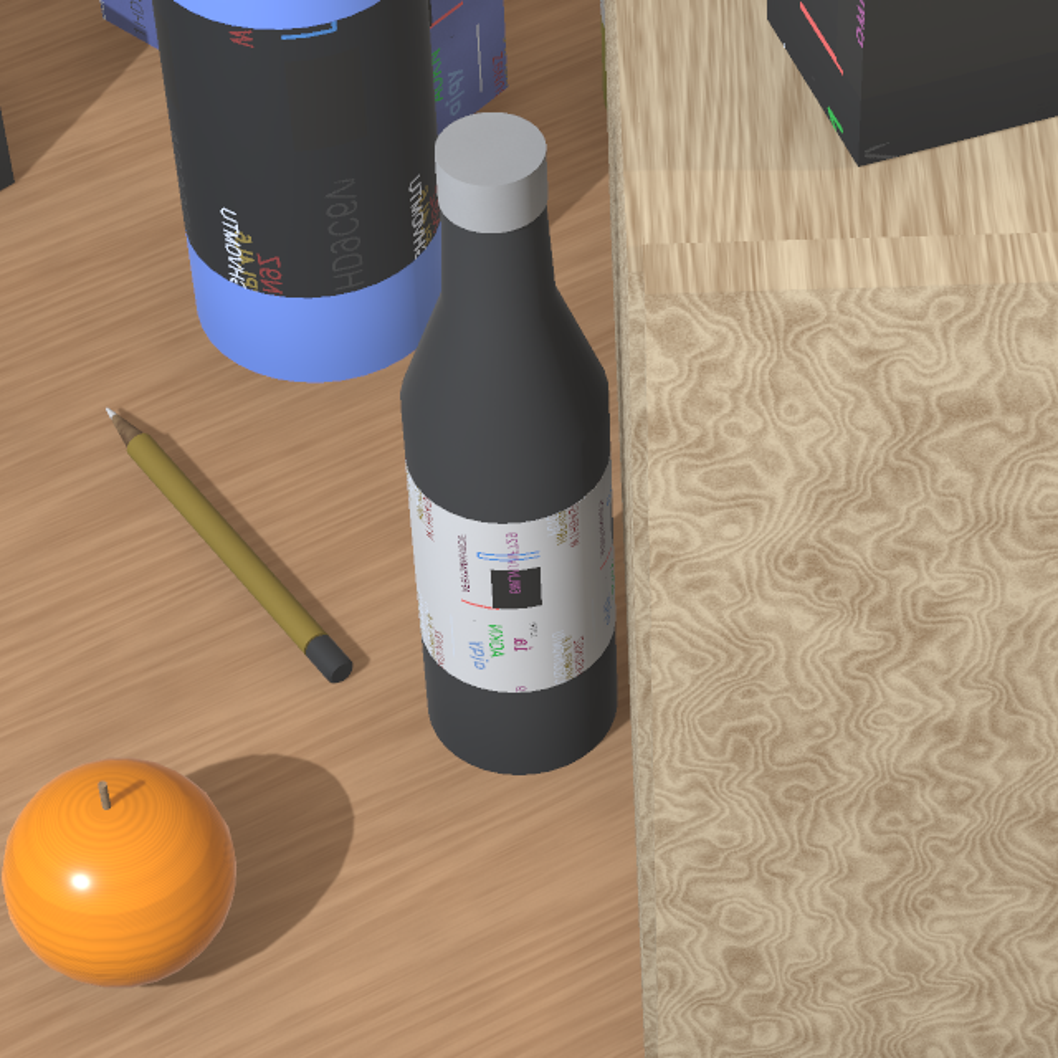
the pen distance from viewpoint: 116 cm
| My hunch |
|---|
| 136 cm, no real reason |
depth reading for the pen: 116 cm
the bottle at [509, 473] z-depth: 101 cm
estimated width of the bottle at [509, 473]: 6 cm
